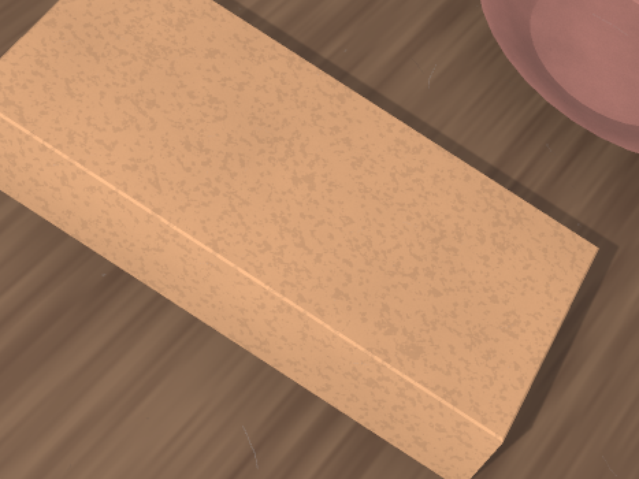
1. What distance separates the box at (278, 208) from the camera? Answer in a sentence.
It's about 22.4 inches away.
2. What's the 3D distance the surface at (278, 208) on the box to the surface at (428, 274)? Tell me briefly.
Somewhere around 2.3 inches.
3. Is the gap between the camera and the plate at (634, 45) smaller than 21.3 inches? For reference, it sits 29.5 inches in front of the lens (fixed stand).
no
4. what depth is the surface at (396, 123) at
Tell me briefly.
Depth: 24.3 inches.
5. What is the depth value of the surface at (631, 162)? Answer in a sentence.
The camera is 27.8 inches from the surface at (631, 162).
